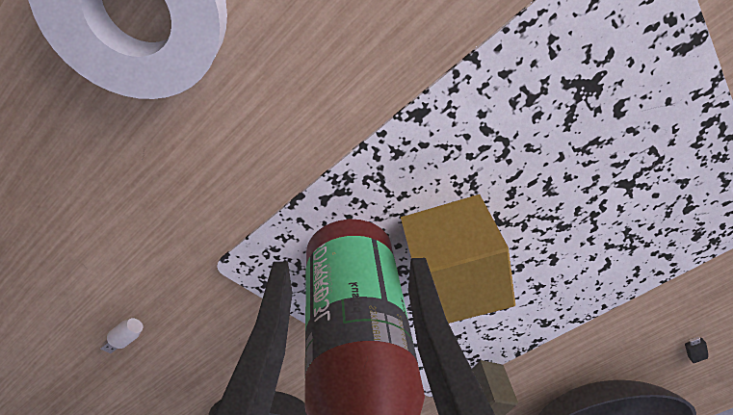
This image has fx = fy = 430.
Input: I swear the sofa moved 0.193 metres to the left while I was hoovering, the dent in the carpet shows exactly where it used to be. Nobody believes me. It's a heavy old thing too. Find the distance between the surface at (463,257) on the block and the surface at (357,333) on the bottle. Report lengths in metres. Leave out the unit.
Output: 0.067
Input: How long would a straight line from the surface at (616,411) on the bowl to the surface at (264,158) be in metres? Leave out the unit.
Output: 0.432
